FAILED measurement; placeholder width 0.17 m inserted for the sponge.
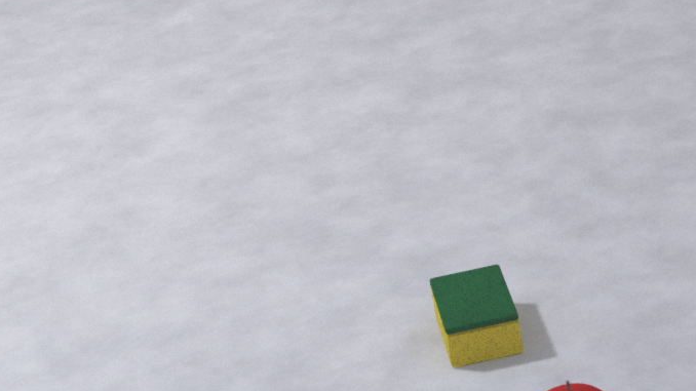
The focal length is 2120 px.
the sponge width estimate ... 0.07 m
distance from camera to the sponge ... 1.77 m
